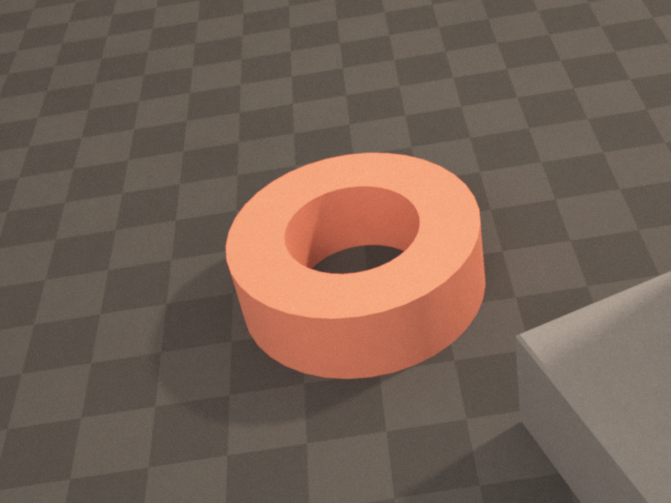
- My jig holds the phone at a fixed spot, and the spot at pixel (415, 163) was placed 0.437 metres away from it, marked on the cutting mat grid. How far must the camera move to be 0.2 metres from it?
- 0.237 metres
